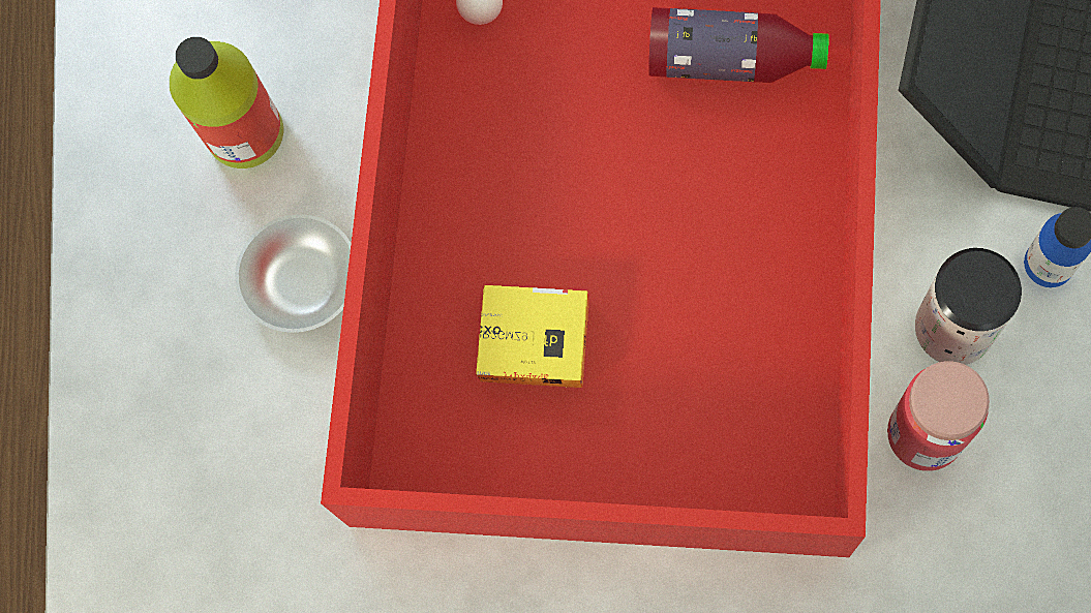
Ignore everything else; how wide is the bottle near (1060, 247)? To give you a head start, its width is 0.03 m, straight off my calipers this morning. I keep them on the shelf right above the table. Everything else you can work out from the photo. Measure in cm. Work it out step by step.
Physical size = 3.0 cm (given)
Answer: 3.0 cm
